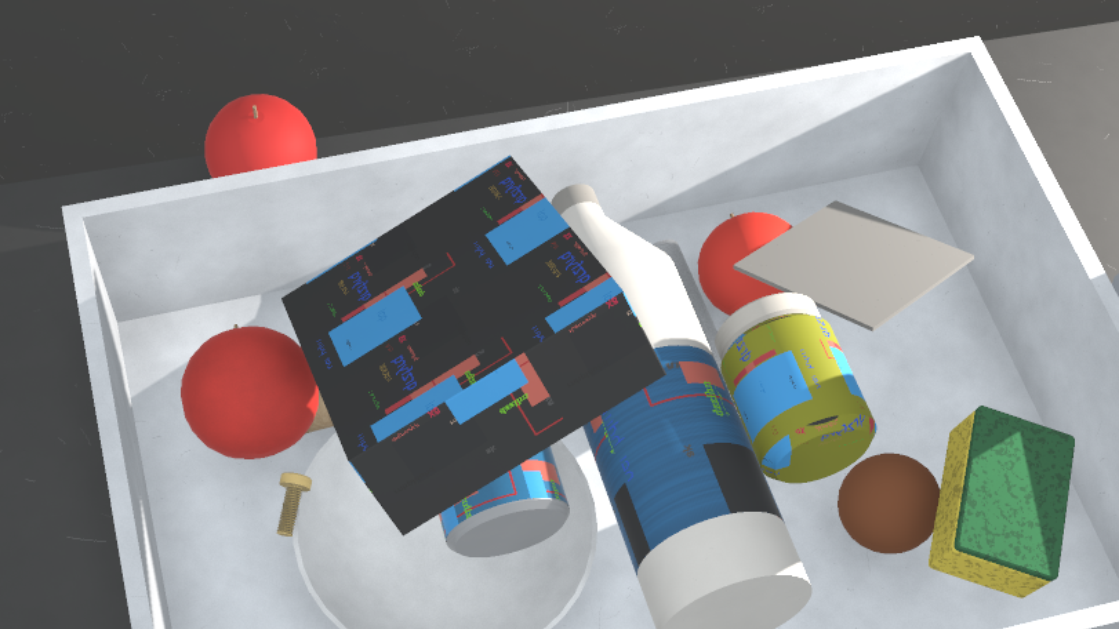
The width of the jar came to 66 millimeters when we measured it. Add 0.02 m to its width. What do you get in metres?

0.086 m

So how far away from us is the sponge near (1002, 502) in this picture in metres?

approximately 0.872 m

